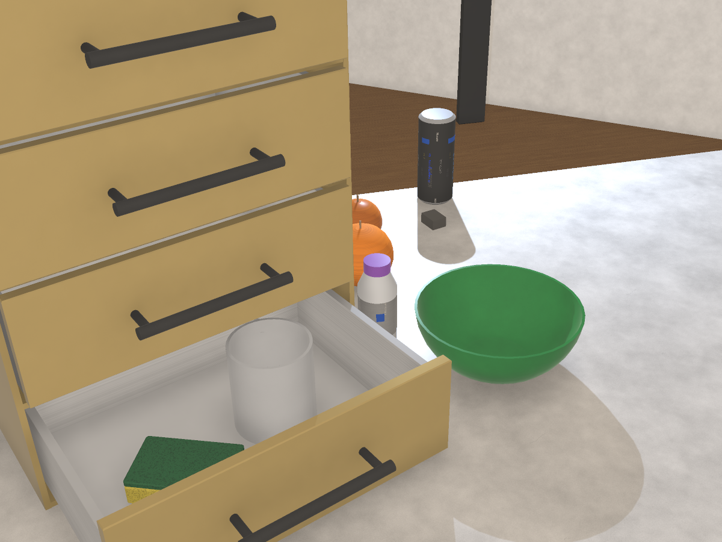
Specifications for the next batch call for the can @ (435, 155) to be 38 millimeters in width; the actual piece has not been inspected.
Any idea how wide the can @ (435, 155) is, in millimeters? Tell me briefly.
Maybe 52 millimeters.
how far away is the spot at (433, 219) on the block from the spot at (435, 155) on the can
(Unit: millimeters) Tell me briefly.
~96 millimeters
